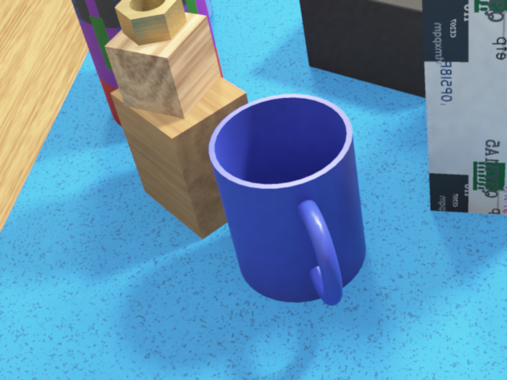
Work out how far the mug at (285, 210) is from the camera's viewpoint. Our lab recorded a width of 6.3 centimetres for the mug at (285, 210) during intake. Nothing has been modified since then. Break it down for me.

True size = 6.3 cm (given)
Edges: (224, 209), (359, 194)
Apparent size = sqrt((359 - 224)^2 + (209 - 194)^2) = 136 px
Focal length: about 870 px
Distance from the camera = focal length * true size / apparent size = 870 * 6.3 / 136 = 40.3 cm
